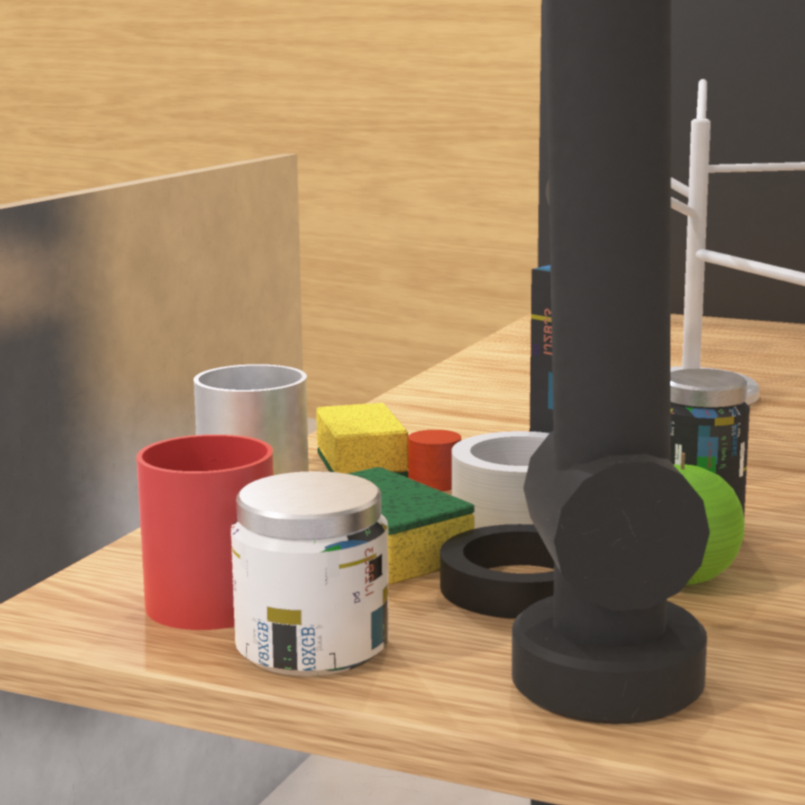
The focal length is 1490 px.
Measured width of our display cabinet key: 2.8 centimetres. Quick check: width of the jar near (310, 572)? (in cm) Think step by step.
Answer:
Depth ≈ 83.5 cm
Edge pixels: (232, 576), (387, 570)
Size in the image = sqrt((387 - 232)^2 + (576 - 570)^2) = 155 px
True size = depth * size in the image / focal length = 83.5 * 155 / 1490 = 8.7 cm
